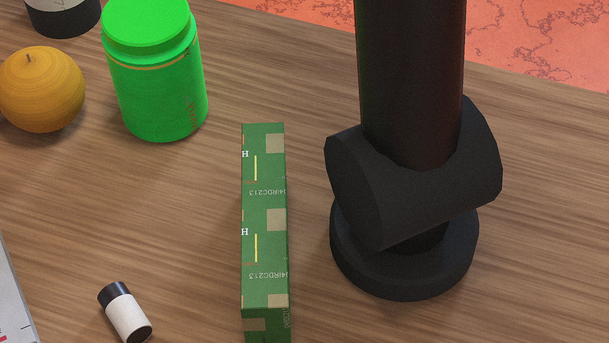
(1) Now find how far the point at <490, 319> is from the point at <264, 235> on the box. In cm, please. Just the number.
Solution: 21
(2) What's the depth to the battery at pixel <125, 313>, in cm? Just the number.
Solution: 73
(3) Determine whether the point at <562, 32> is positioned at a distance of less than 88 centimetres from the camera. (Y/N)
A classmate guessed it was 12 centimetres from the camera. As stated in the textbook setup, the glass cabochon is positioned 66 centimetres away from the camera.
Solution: N
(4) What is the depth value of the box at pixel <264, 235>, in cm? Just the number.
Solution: 70
